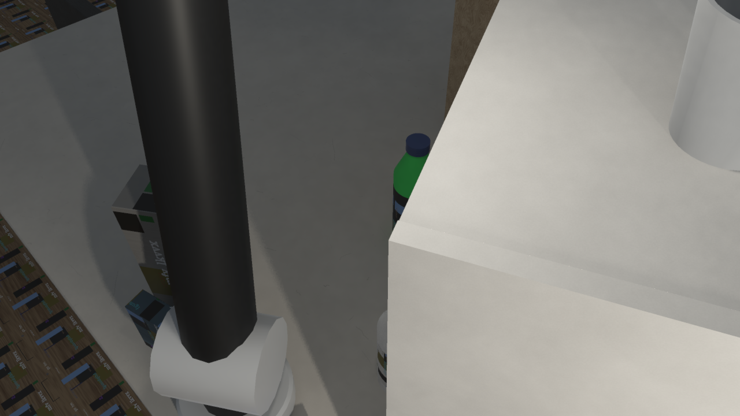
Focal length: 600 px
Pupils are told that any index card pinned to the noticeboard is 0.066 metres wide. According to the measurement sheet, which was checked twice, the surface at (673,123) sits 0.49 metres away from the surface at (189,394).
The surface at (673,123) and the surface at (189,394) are 0.49 metres apart.
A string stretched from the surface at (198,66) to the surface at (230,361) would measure 0.29 metres.
